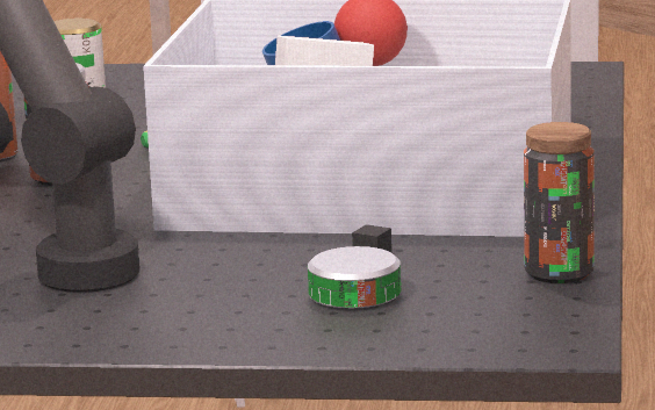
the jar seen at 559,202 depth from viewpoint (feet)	7
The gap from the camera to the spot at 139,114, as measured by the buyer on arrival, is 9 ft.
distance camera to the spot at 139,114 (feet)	9
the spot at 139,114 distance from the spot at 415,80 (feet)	2
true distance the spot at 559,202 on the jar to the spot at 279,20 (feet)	2
